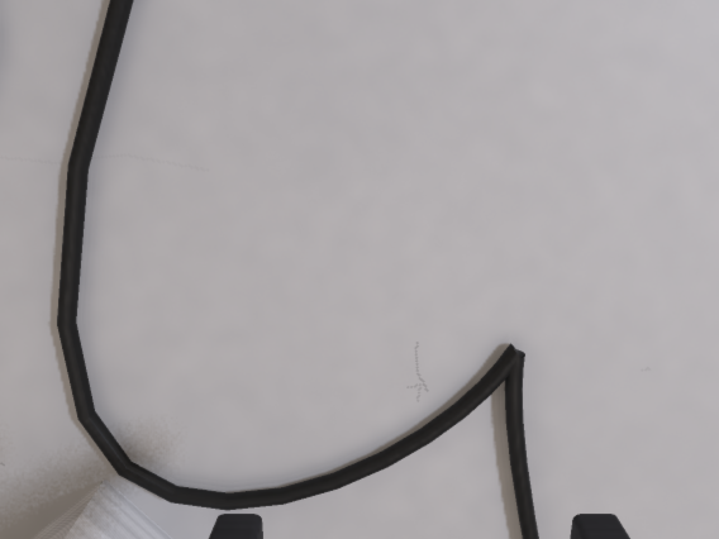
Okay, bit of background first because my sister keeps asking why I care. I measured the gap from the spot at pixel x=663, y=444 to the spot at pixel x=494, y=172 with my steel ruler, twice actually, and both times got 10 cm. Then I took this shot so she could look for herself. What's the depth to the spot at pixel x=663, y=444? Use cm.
18.9 cm
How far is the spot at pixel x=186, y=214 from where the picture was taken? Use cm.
17.3 cm
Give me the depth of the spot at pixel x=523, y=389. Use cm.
18.5 cm
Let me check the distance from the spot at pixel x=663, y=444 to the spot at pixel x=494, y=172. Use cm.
10 cm
